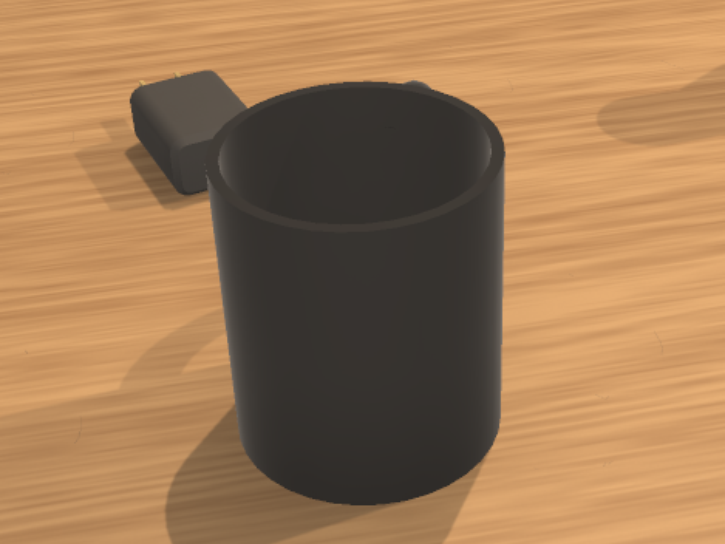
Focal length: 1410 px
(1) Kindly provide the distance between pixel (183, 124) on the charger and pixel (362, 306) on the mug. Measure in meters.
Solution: Approx. 0.166 meters
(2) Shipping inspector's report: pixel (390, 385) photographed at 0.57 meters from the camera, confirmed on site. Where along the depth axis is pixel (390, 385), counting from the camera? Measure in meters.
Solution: 0.57 meters
